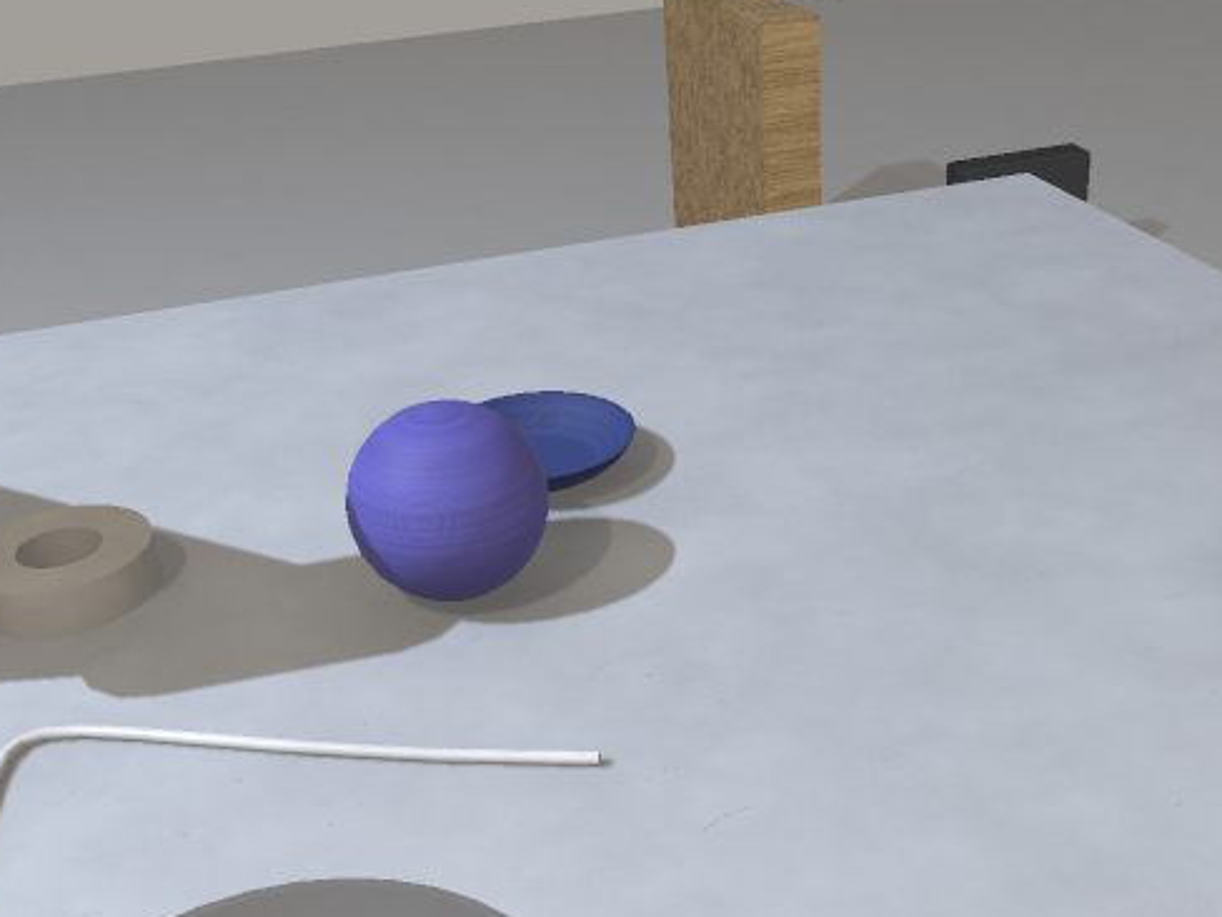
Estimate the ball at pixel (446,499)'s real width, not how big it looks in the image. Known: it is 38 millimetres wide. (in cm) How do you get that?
Physical size = 3.8 cm (your figure)
So the width is 3.8 cm.
